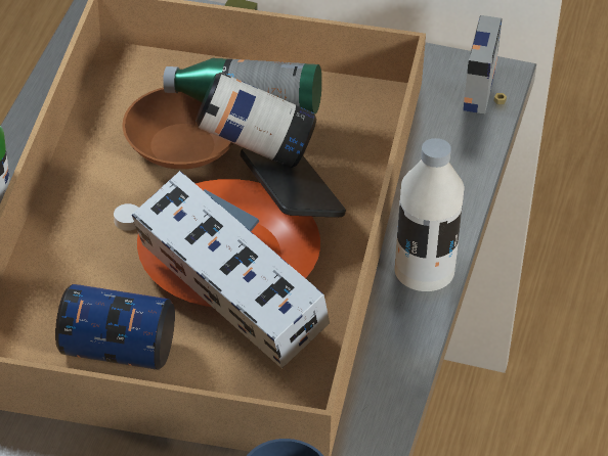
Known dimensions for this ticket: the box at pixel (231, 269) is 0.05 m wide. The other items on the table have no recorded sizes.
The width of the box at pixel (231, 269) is 0.05 m.
